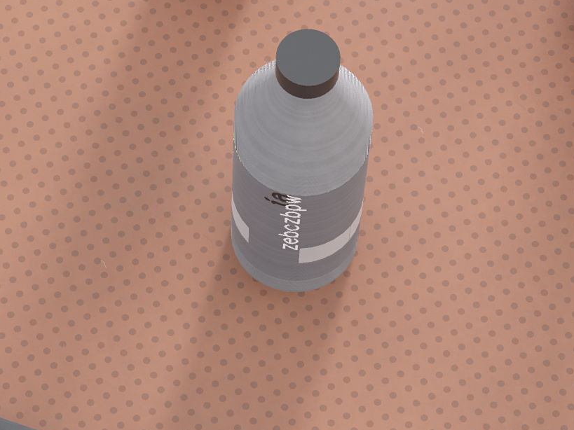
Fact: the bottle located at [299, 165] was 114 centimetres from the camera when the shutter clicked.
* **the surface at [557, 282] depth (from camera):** 126 centimetres
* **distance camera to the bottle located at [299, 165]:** 114 centimetres
